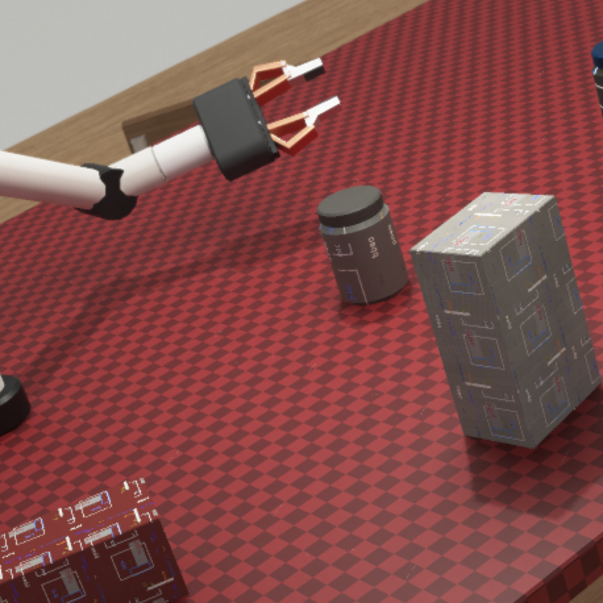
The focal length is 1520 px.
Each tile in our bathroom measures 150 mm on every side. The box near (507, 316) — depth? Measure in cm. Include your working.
Actual span ~ 19.2 cm
Opposite edges: (476, 198), (537, 444)
Span in the image = sqrt((537 - 476)**2 + (444 - 198)**2) = 253 px
Depth = focal length * actual span / span in the image = 1520 * 19.2 / 253 = 115.4 cm
